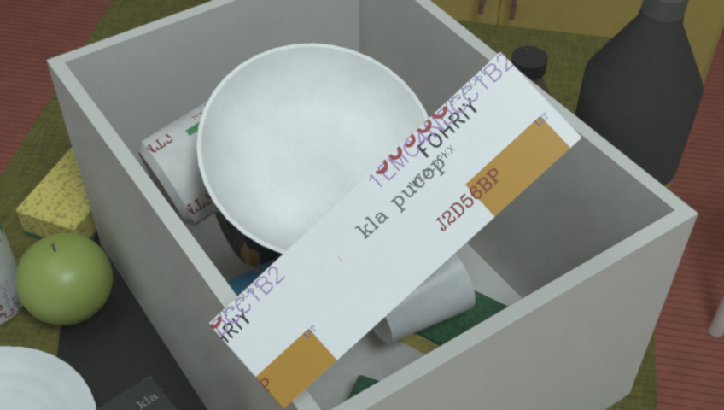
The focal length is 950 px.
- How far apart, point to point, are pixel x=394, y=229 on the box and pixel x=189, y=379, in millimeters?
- They're about 372 millimetres apart.
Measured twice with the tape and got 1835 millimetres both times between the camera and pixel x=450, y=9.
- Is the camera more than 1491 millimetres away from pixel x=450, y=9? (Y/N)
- Y
